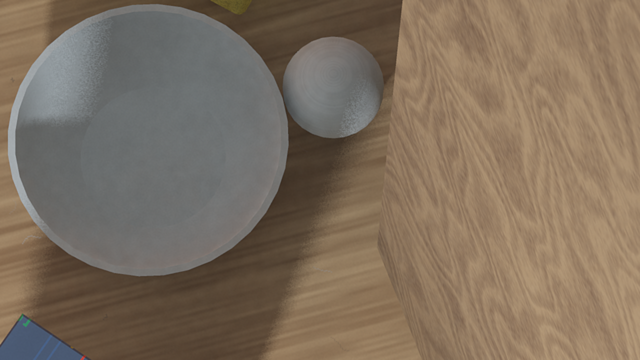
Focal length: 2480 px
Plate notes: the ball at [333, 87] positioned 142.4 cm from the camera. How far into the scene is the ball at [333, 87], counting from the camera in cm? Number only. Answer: 142.4
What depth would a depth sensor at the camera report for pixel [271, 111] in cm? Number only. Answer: 144.2
